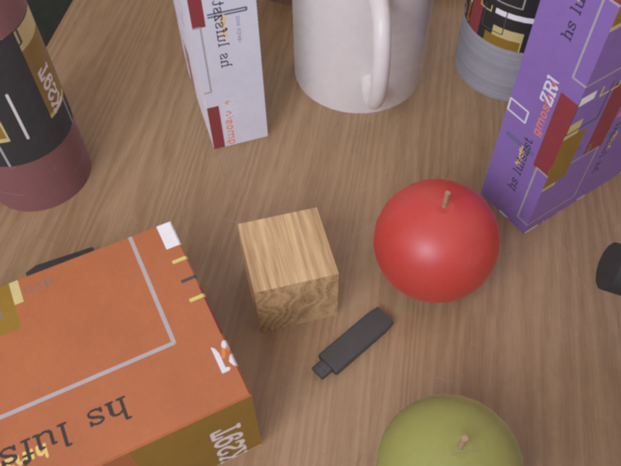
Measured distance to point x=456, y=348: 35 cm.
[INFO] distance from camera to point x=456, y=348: 35 cm
